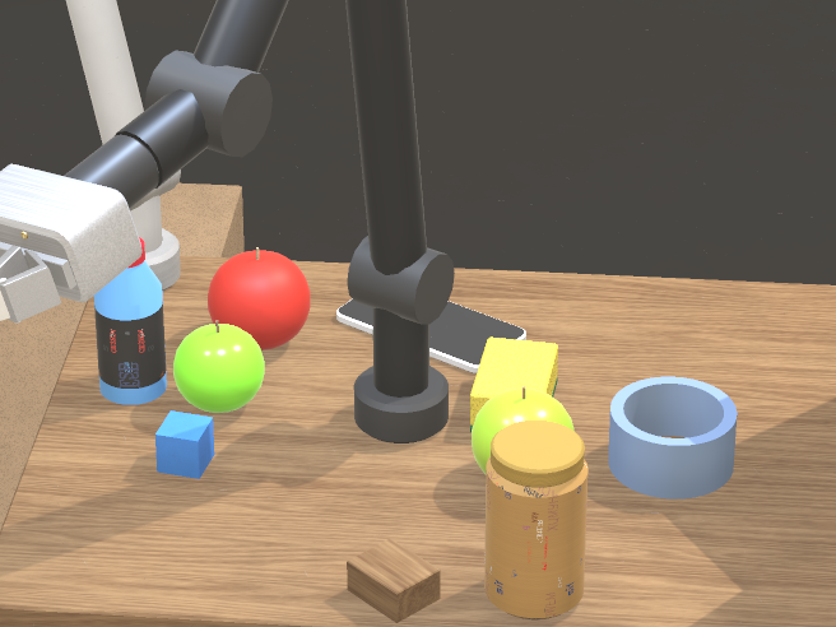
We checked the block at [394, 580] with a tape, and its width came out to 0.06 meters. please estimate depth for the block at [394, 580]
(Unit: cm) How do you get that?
True size = 6.0 cm (given)
Endpoints: (357, 555), (429, 603)
Size in the image = sqrt((429 - 357)^2 + (603 - 555)^2) = 87 px
Focal length: about 2790 px
Distance = focal length * true size / size in the image = 2790 * 6.0 / 87 = 192.4 cm
